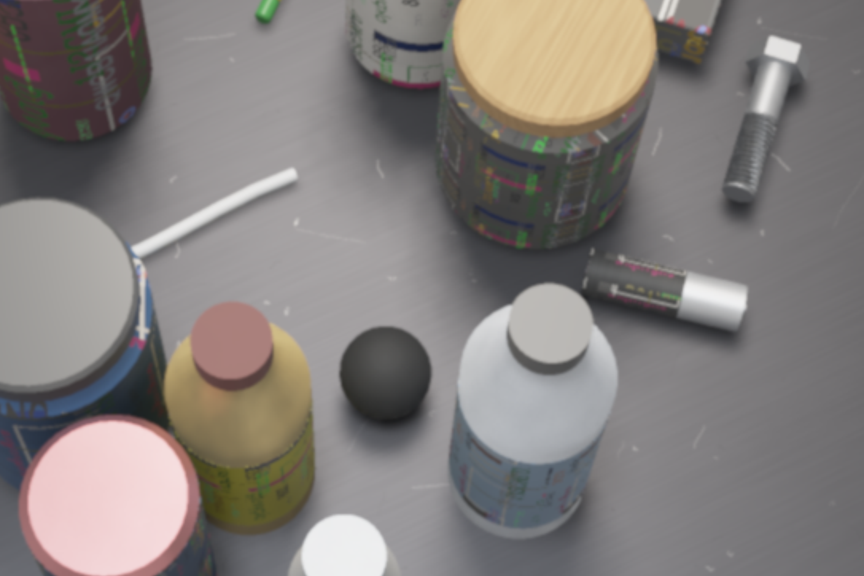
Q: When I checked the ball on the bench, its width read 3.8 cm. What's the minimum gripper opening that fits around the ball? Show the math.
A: Actual span = 3.8 cm (given)
Answer: 3.8 cm
